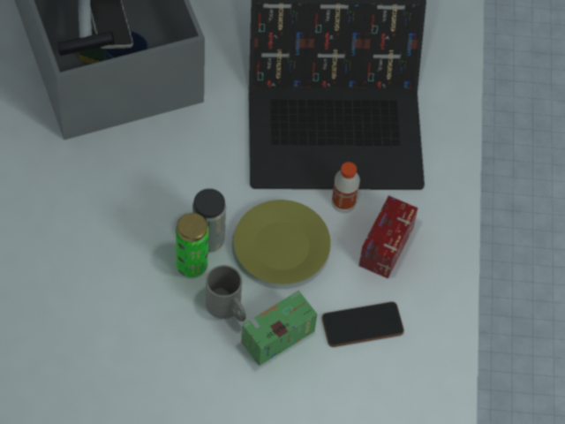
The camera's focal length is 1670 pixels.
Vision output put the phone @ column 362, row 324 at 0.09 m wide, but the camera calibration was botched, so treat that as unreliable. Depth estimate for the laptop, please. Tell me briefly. The scene depth at the laptop is 3.48 m.
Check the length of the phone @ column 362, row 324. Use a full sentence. The longest visible dimension of the phone @ column 362, row 324 is 0.15 m.
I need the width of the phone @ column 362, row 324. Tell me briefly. Measured across, the phone @ column 362, row 324 comes to 0.07 m.
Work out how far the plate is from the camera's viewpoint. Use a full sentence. The range from the camera to the plate is 3.3 m.
